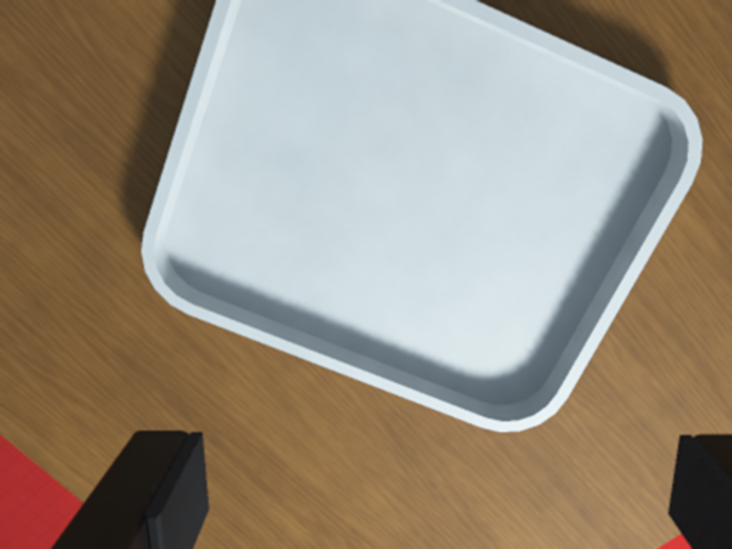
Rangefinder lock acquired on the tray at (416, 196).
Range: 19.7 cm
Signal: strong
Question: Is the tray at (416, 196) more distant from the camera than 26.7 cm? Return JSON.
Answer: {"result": false}

